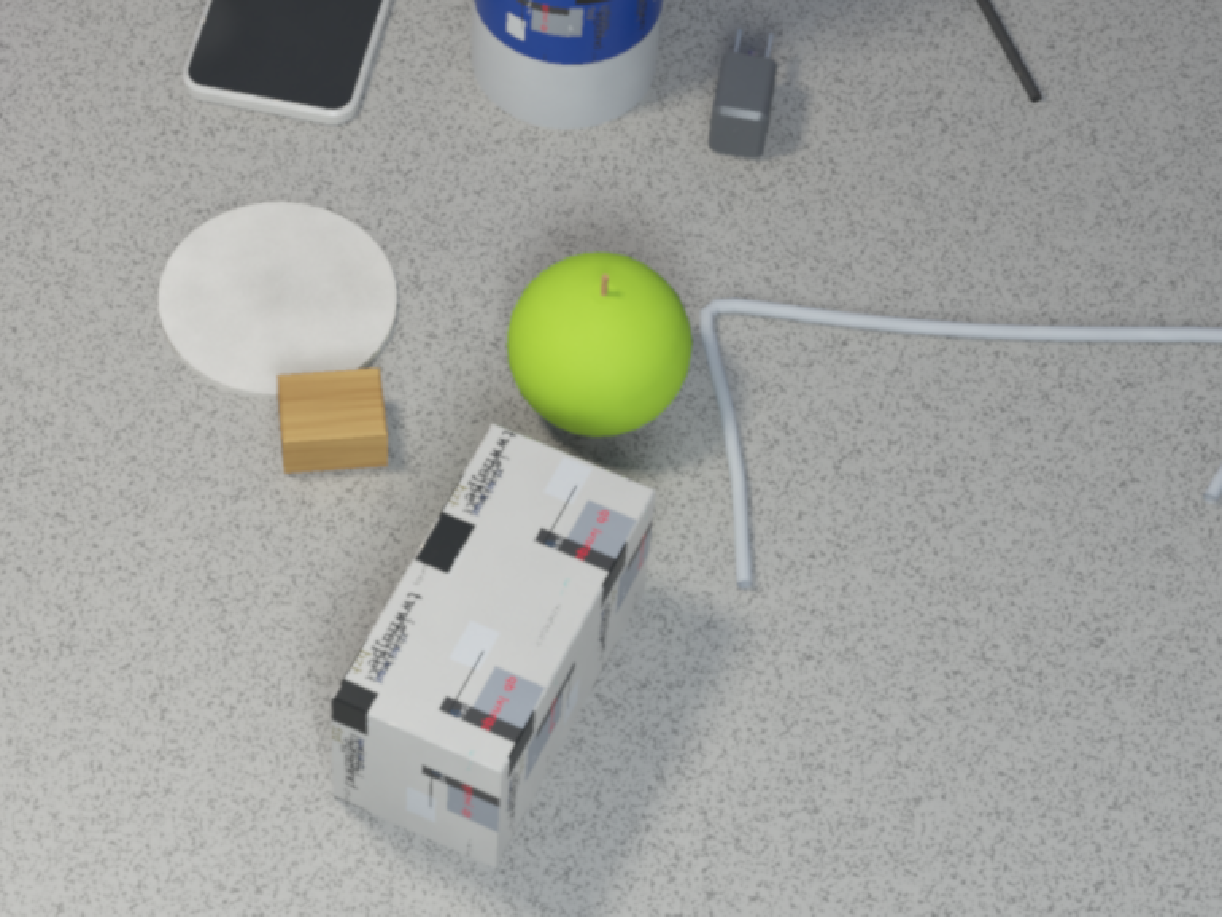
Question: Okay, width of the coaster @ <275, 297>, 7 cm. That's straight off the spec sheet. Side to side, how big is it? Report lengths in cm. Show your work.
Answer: True size = 7.0 cm (as stated)
There's nothing to calculate: the width is 7.0 cm.
